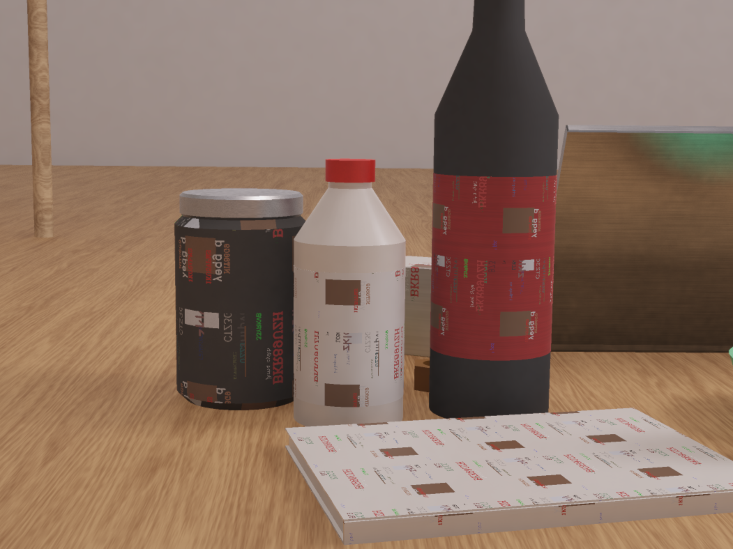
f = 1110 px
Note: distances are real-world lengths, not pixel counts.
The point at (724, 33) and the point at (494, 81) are 360 centimetres apart.
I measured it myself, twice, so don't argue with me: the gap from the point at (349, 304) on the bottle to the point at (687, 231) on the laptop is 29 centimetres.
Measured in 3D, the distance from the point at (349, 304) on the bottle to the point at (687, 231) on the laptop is 29 centimetres.
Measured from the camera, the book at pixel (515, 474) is 53 centimetres away.
